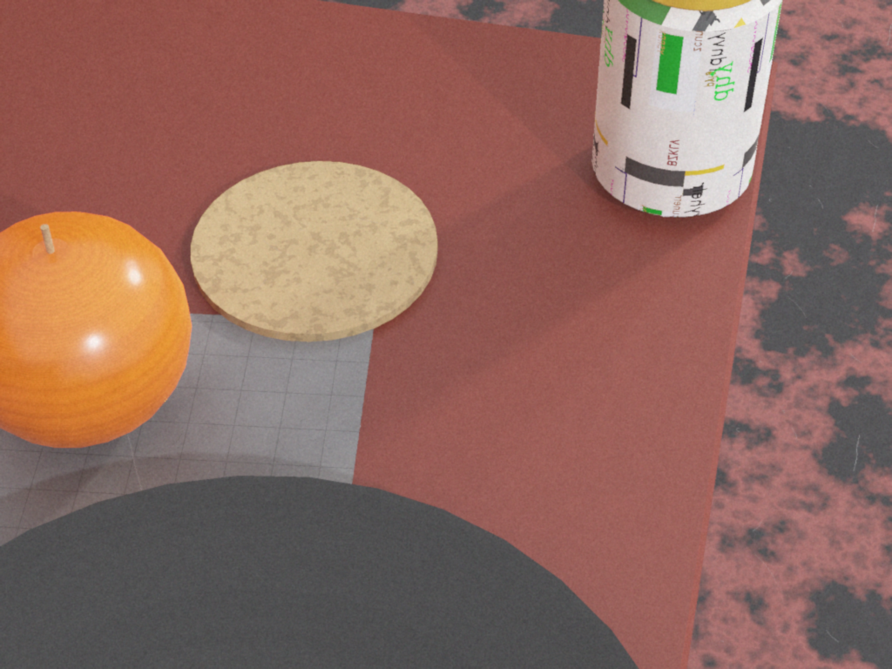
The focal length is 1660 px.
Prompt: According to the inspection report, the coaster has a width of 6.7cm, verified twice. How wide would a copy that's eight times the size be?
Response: 53.6cm.

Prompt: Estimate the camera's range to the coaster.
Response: 45.2cm.

